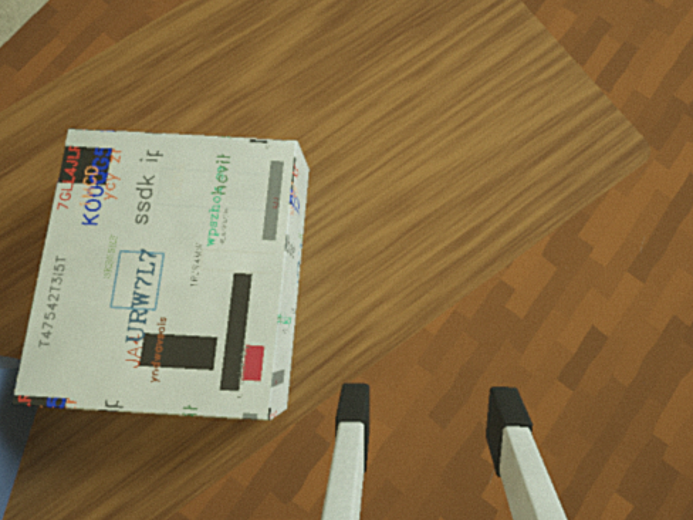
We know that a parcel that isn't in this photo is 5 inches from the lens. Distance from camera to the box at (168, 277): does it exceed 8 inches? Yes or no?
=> yes
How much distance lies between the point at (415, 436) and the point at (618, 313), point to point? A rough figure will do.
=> 6 inches
